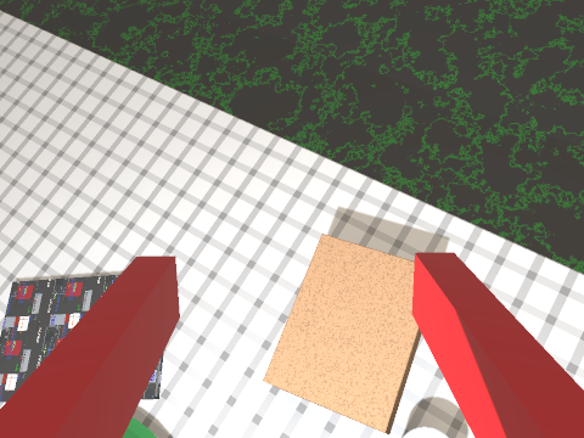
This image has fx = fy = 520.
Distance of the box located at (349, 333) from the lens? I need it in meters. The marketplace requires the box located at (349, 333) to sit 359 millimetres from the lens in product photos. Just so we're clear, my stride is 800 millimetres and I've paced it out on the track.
about 0.427 m

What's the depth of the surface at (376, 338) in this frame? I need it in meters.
about 0.421 m

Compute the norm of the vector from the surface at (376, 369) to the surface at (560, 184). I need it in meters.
about 1.274 m

